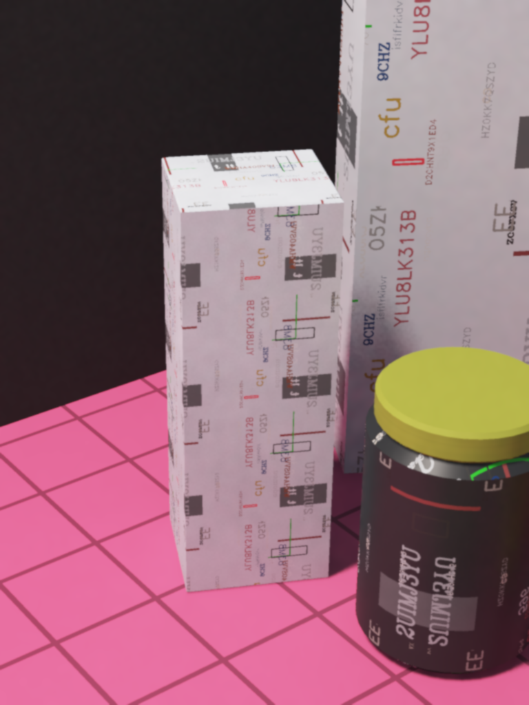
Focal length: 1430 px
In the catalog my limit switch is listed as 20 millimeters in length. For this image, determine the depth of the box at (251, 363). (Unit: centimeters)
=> 64.9 cm
